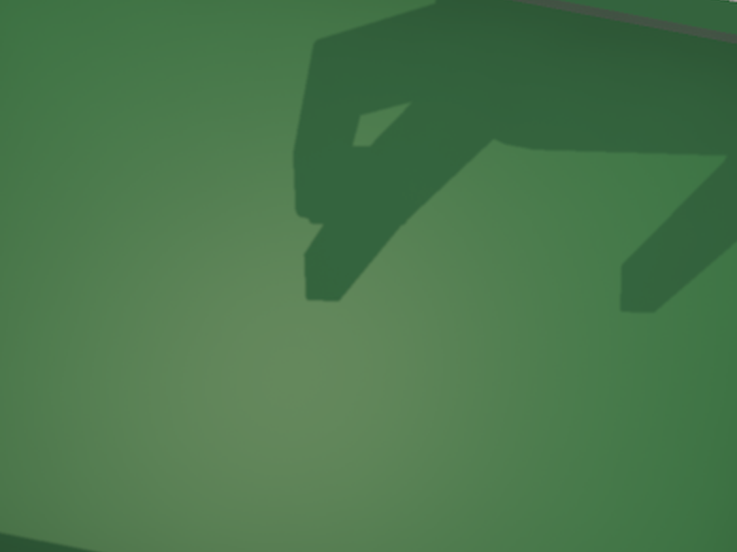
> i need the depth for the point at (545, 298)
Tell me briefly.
Looks like 0.182 m.
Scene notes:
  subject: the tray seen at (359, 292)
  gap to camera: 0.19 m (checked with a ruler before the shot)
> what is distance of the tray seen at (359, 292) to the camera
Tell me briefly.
From what you told me, 0.19 m.
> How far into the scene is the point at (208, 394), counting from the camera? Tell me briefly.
0.2 m from the camera.
